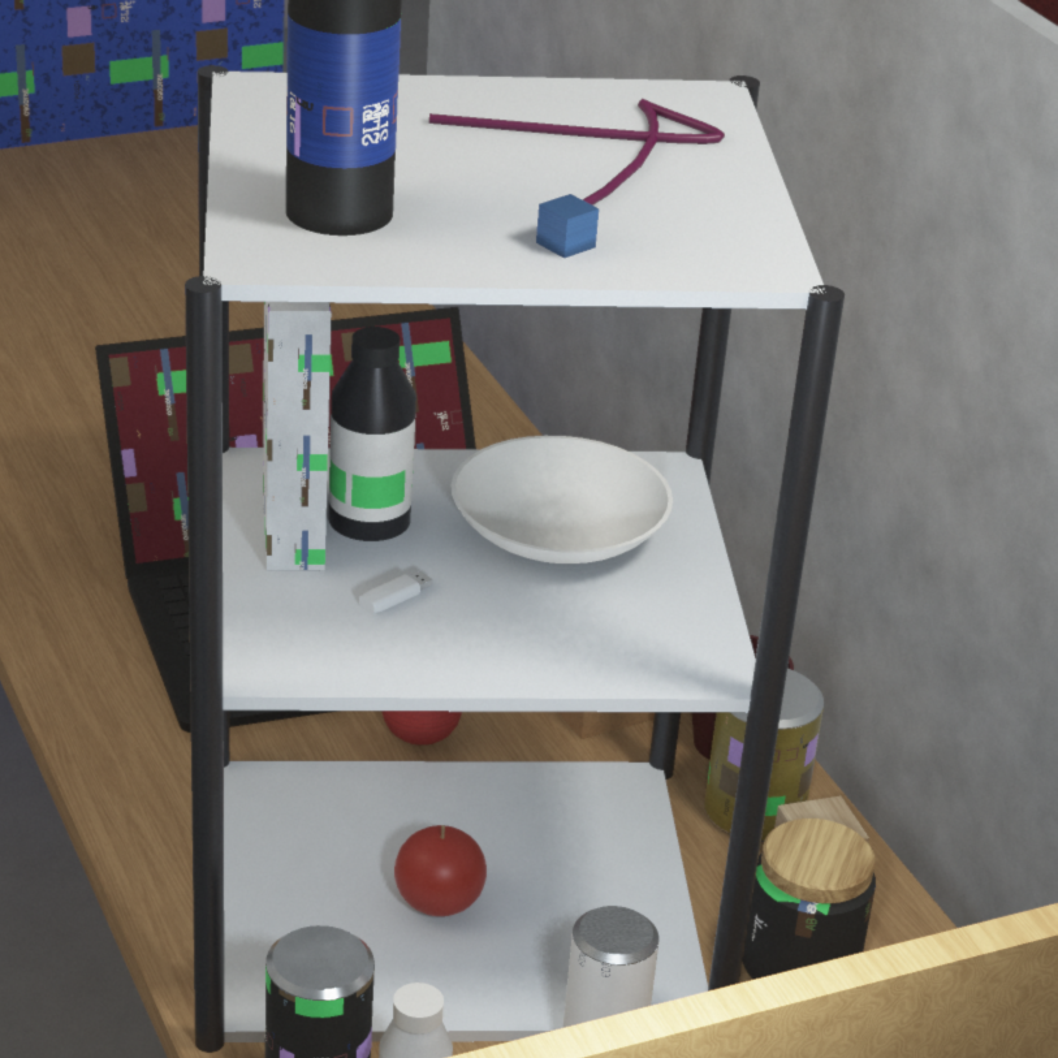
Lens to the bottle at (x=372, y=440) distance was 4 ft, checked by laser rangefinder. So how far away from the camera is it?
4 ft
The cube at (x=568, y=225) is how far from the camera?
about 3 ft
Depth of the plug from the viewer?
about 4 ft
